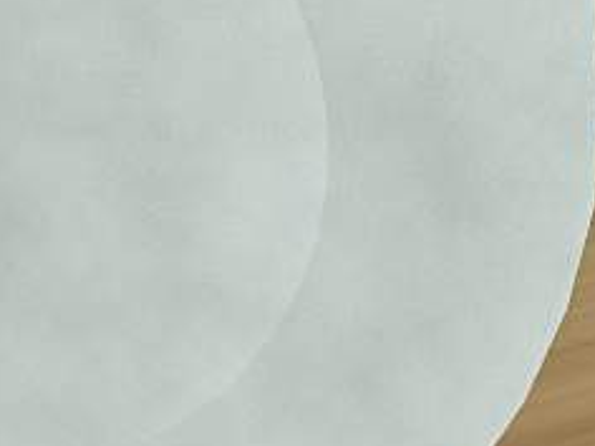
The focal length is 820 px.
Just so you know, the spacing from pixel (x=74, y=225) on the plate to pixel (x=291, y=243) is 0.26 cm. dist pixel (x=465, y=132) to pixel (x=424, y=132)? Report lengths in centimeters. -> 0.9 cm
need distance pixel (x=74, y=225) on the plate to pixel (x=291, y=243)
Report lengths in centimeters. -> It looks closer to 5.1 cm, so I'd double-check that 0.26 cm.
